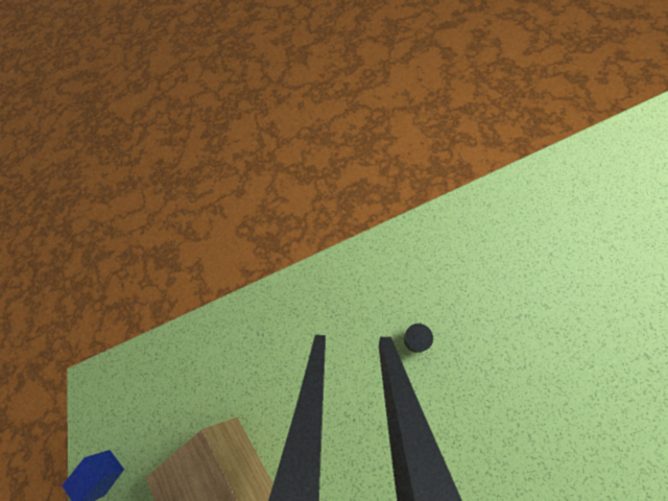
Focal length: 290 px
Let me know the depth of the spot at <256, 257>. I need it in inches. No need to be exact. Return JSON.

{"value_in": 47}

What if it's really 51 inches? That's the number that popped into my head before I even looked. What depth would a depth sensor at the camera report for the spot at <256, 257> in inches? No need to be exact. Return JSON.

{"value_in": 47}

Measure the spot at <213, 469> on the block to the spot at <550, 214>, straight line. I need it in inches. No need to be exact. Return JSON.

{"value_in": 15}

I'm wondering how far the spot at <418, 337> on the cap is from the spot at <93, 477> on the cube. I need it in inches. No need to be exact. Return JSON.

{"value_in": 12}

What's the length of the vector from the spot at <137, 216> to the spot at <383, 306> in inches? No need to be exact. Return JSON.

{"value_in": 59}

